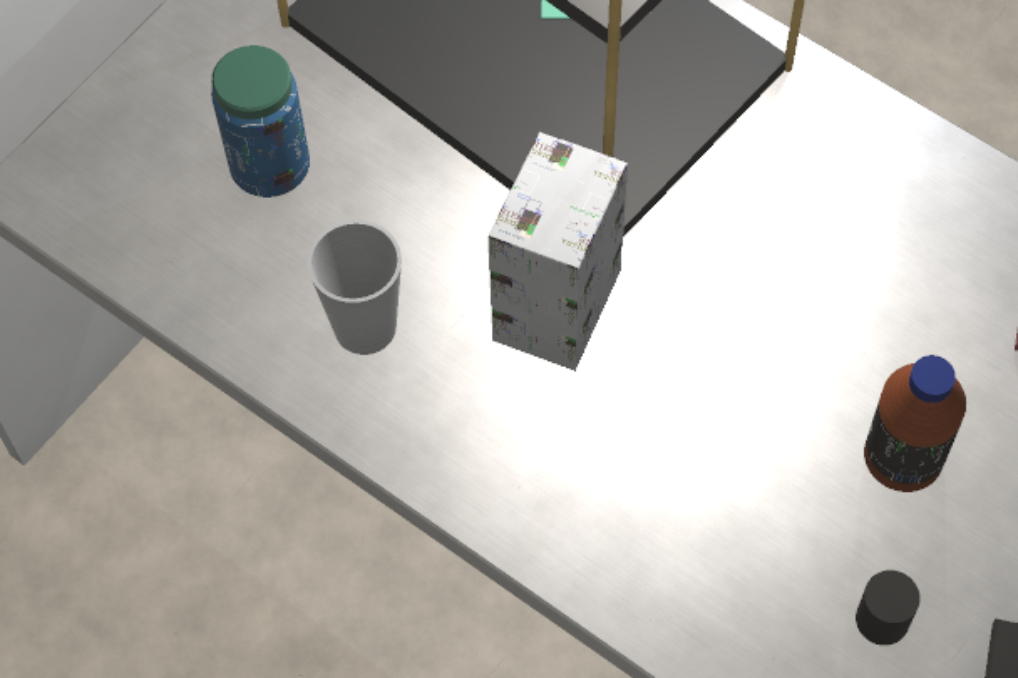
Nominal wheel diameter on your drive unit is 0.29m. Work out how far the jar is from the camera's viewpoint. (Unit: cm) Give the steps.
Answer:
Real span ≈ 6.0 cm
Opposite edges: (219, 129), (300, 113)
Apparent span = √((300 − 219)² + (129 − 113)²) = 83 px
Focal length ≈ 2130 px
Distance = focal length × real span / apparent span = 2130 × 6.0 / 83 = 154.0 cm
